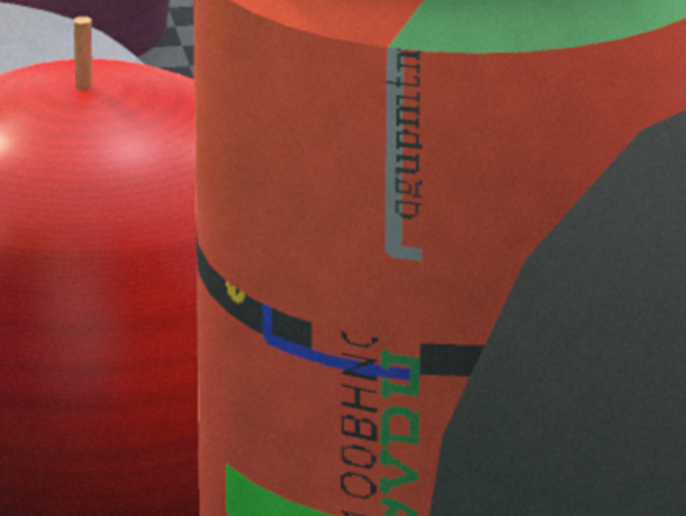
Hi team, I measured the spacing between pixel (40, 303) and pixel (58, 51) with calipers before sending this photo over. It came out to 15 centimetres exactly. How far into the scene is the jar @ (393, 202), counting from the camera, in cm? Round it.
56 centimetres.
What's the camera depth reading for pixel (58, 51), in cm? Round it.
83 centimetres.
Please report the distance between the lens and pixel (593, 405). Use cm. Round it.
47 centimetres.
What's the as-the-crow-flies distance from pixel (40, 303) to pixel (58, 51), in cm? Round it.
15 centimetres.
